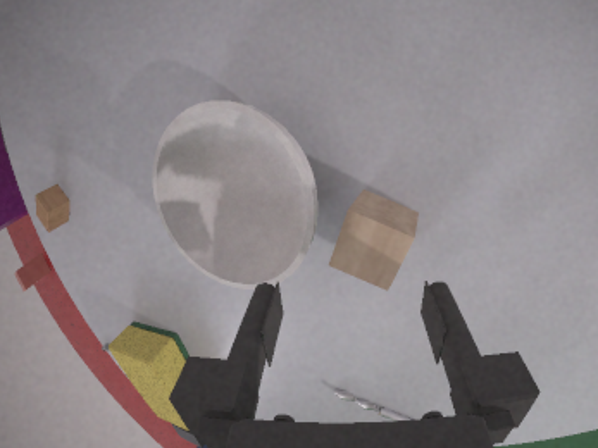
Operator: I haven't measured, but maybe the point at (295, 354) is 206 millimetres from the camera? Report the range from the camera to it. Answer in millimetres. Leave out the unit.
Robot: 198
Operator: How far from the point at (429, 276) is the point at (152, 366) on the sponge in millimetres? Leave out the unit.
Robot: 216
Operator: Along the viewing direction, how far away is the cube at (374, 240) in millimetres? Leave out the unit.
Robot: 114
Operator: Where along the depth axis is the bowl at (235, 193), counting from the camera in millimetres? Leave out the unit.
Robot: 159
